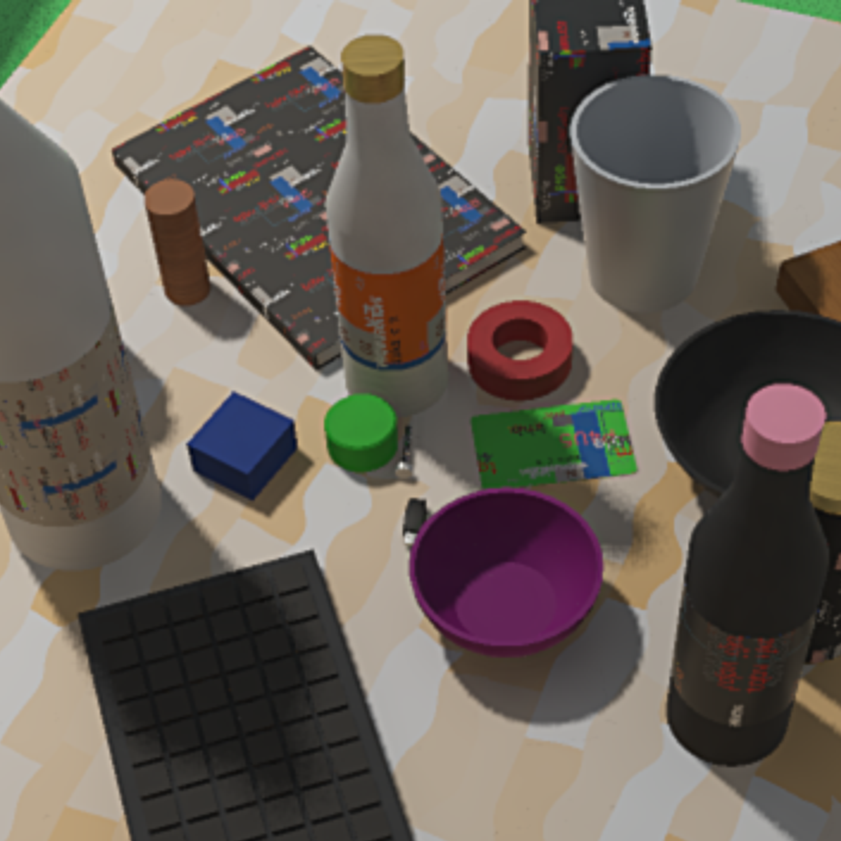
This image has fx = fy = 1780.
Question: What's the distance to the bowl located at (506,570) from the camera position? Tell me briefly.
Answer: Depth: 944 mm.

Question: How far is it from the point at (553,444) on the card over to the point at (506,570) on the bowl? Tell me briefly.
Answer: Around 92 mm, point to point.

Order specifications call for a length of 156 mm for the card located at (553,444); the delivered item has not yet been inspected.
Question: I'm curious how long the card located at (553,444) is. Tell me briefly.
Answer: 85 mm or so.

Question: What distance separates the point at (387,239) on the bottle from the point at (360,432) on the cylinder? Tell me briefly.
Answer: I get 122 mm.

